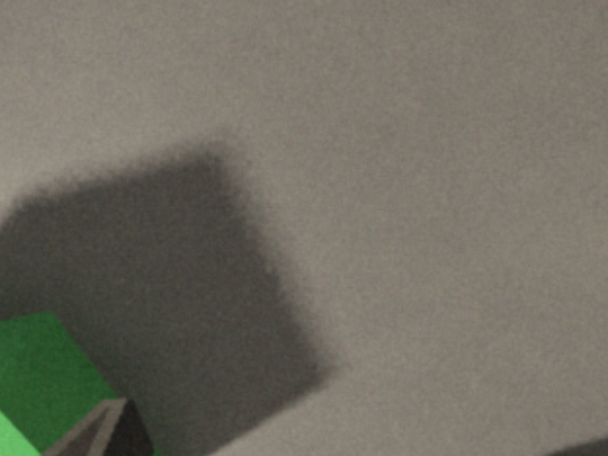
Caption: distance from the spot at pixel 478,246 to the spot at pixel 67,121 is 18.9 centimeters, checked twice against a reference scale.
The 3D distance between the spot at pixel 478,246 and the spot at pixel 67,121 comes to 18.9 centimeters.
